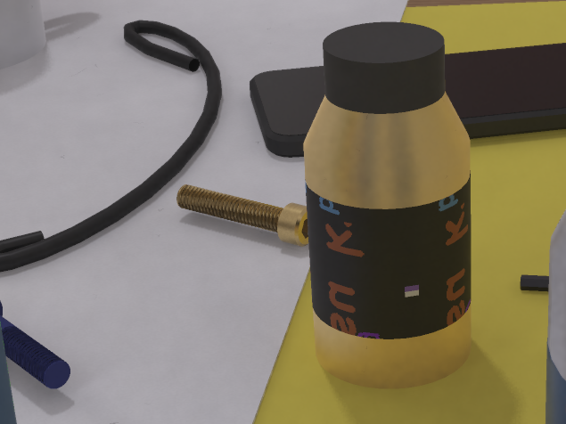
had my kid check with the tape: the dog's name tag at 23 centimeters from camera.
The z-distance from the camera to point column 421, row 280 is 37.5 centimeters.
